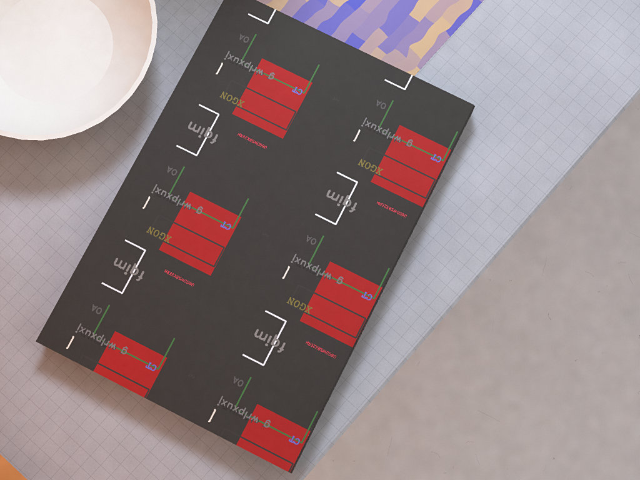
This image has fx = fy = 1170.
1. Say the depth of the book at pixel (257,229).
70.4 centimeters
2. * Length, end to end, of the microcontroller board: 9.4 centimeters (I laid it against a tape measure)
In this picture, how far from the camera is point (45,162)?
73.1 centimeters
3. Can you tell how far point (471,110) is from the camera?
71.9 centimeters
